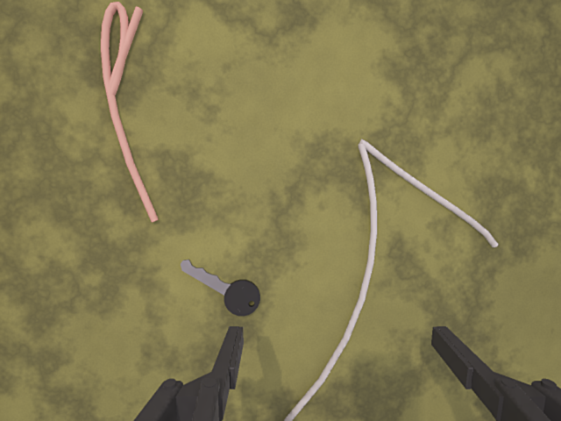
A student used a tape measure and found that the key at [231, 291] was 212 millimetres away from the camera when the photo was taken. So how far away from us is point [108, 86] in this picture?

196 millimetres.

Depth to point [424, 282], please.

228 millimetres.

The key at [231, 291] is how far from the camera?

212 millimetres.

